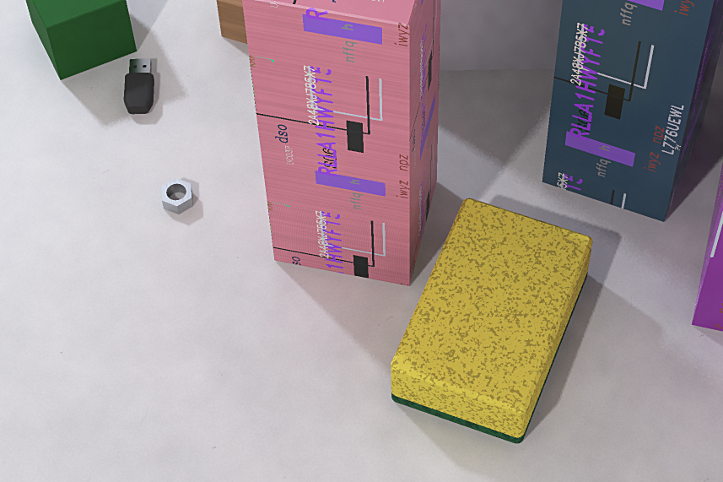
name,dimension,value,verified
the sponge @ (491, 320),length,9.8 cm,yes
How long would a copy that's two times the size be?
19.6 cm
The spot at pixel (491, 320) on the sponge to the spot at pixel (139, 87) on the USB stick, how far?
roughly 22 cm
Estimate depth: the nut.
roughly 83.1 cm
